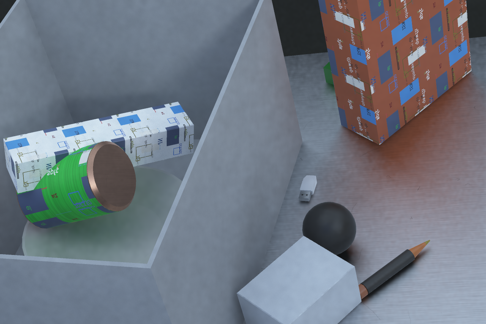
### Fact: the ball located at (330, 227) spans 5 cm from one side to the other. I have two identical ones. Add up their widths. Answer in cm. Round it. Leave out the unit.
10

